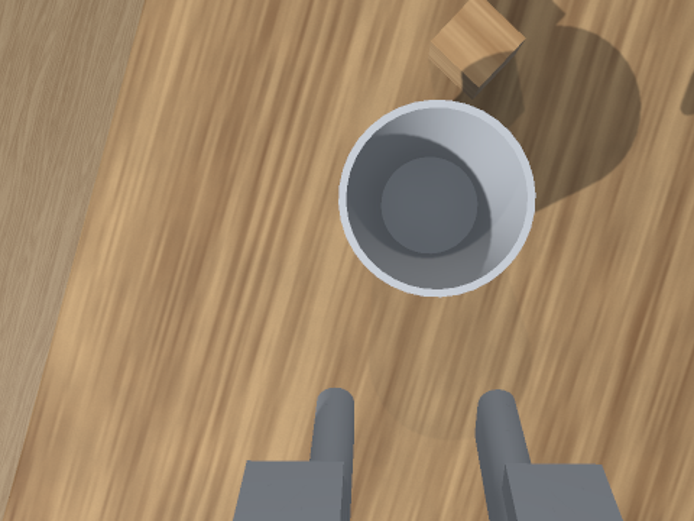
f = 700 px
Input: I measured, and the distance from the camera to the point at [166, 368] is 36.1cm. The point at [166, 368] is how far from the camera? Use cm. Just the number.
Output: 36.1
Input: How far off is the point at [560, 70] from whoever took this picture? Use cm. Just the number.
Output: 33.9
